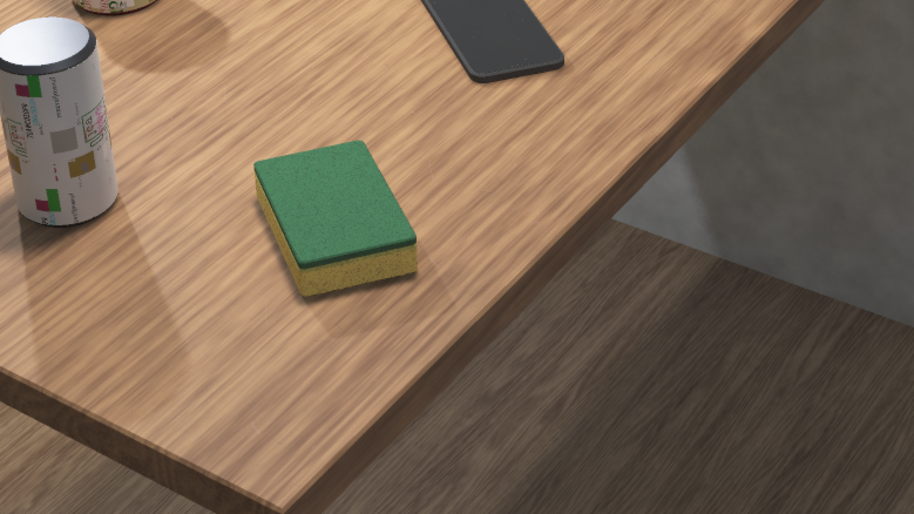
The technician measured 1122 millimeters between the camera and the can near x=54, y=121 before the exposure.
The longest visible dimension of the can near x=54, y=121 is 134 millimeters.
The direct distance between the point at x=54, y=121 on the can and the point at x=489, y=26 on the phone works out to 364 millimeters.
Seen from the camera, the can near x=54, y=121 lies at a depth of 1122 millimeters.
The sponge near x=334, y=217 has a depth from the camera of 1118 millimeters.
